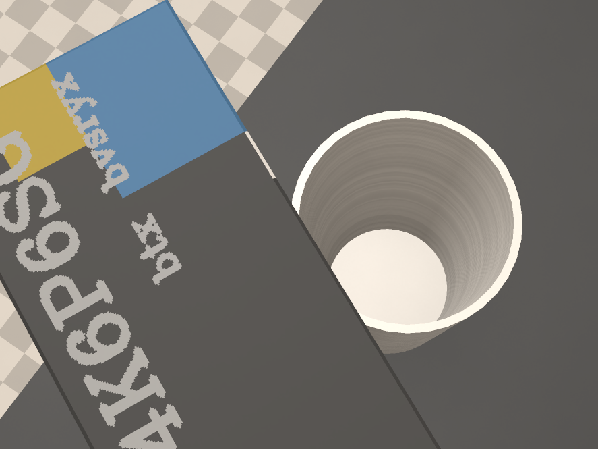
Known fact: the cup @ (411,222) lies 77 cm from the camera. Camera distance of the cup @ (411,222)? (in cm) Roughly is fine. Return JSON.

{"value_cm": 77}

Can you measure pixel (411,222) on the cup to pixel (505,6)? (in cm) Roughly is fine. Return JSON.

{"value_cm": 17}

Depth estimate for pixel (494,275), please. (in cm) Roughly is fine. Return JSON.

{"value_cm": 64}

